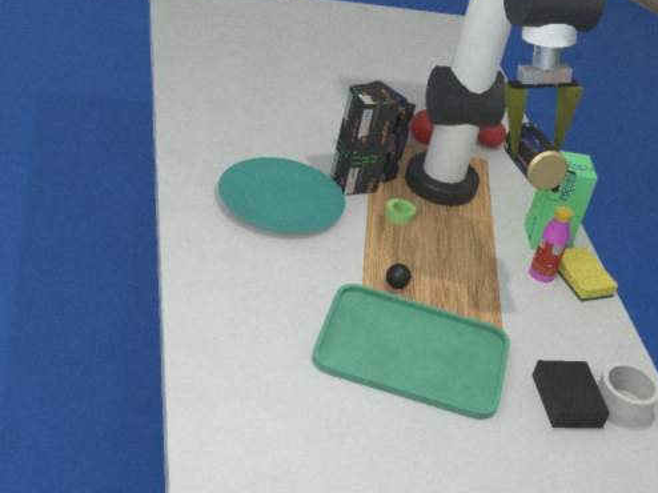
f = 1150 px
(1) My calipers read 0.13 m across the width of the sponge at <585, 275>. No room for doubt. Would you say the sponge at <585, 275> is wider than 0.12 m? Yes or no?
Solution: Yes
